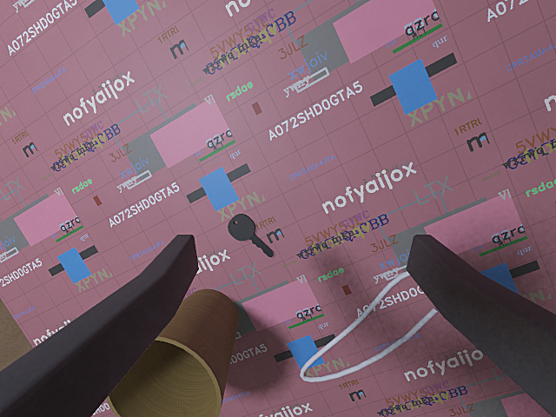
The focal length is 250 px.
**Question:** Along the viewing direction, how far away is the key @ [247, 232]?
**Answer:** approximately 23.6 centimeters

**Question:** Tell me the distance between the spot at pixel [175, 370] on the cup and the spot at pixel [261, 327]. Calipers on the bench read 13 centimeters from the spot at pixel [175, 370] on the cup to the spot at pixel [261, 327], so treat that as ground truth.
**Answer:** 13 centimeters

